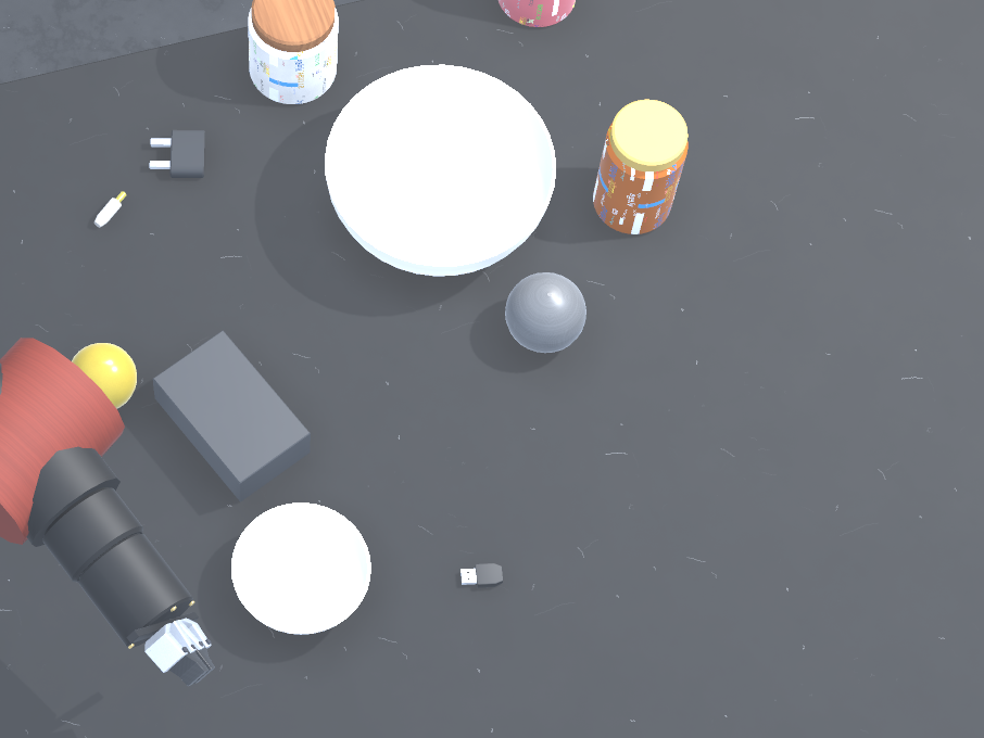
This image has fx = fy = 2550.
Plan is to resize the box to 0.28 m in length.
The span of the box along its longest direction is 0.12 m.
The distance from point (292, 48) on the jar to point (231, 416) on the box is 0.32 m.
